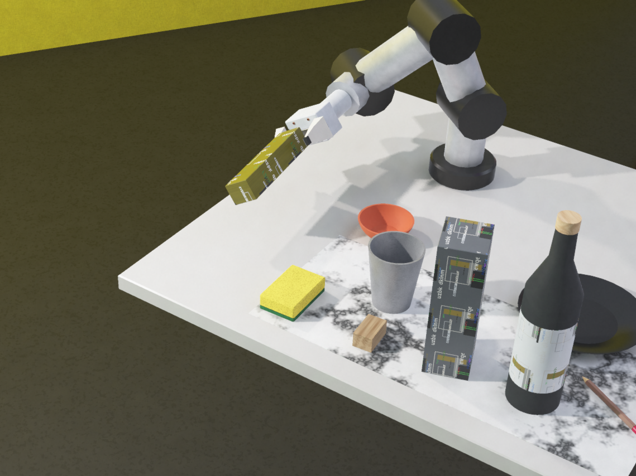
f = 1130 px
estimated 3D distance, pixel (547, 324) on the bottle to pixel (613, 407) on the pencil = 19 centimeters
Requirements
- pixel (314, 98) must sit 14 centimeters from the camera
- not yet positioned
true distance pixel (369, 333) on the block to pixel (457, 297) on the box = 17 centimeters
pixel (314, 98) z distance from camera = 412 centimeters
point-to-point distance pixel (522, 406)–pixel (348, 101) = 69 centimeters
